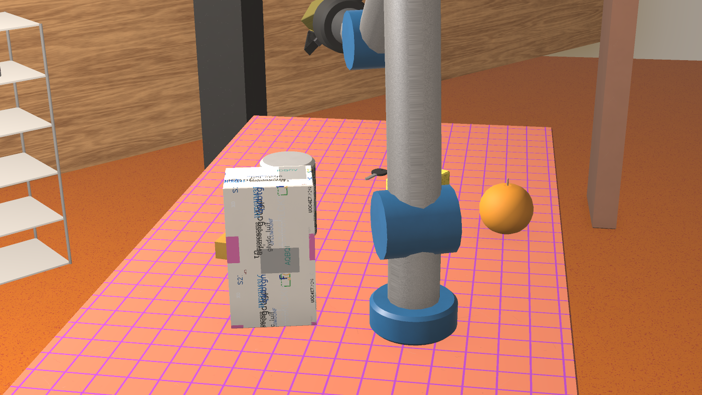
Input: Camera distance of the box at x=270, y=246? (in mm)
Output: 1049 millimetres
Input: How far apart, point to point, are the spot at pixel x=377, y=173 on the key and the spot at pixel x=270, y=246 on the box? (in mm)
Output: 518 millimetres
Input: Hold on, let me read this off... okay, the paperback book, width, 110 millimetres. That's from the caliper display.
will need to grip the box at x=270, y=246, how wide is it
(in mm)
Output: 95 millimetres
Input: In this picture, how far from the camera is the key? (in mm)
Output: 1543 millimetres
